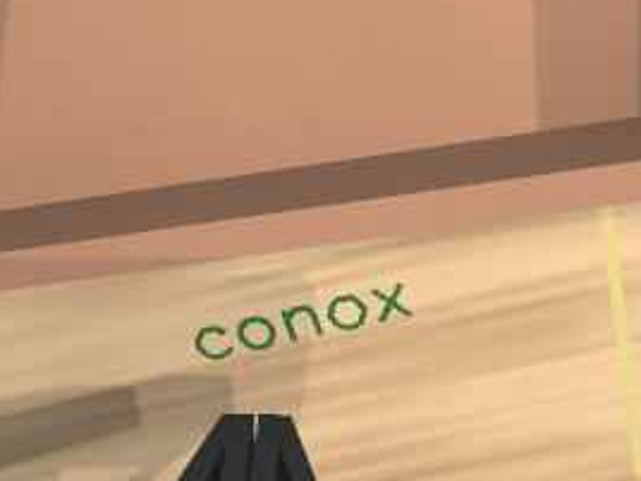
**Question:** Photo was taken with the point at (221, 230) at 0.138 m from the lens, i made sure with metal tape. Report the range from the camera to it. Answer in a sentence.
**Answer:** In camera coordinates, the point at (221, 230) has a depth of 0.138 m.

